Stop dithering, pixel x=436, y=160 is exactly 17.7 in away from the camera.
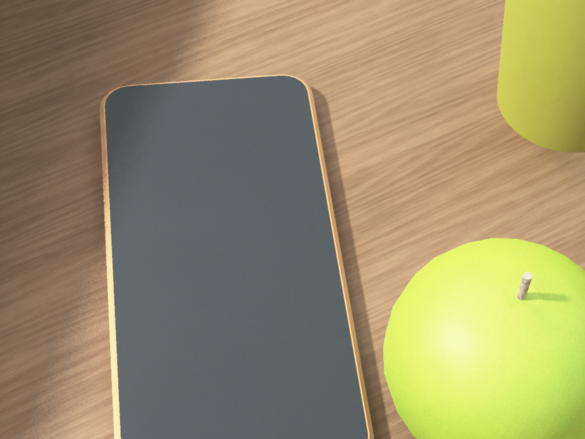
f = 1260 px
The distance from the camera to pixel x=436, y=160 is 17.7 in.
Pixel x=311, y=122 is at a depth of 17.6 in.
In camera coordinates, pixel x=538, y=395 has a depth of 13.1 in.
